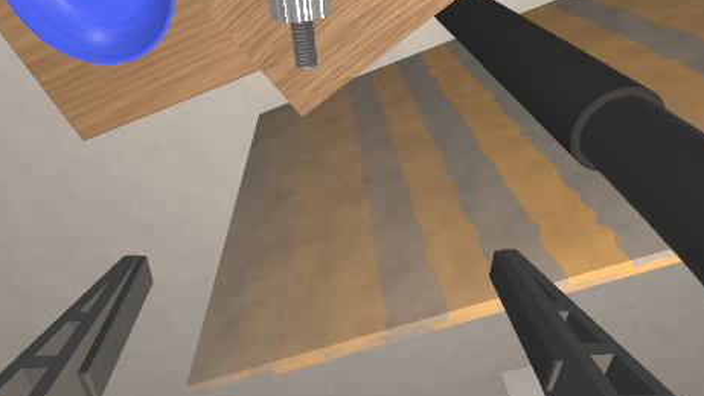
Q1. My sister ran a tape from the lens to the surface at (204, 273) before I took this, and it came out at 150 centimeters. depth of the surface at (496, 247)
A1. Approx. 54.1 centimeters.

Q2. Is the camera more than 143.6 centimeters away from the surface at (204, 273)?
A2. Yes.

